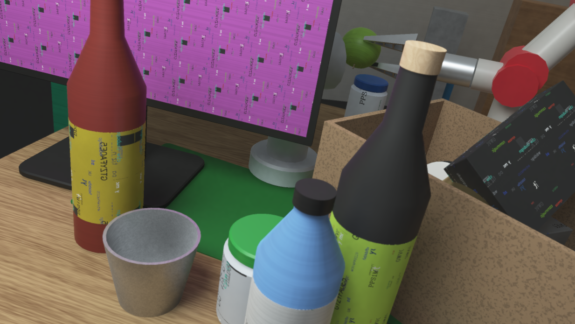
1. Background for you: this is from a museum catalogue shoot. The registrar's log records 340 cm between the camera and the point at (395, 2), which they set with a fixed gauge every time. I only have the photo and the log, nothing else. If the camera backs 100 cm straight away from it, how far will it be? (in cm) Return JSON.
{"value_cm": 440}
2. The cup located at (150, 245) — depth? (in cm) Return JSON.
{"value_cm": 49.5}
